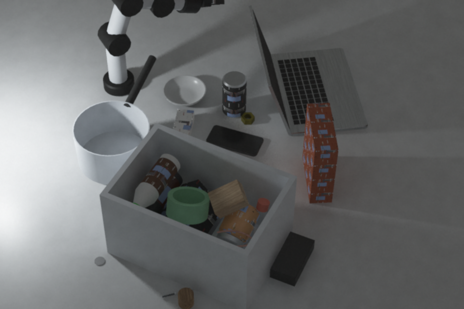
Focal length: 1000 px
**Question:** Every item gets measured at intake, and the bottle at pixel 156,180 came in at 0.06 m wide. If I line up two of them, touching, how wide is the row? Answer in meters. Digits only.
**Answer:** 0.12

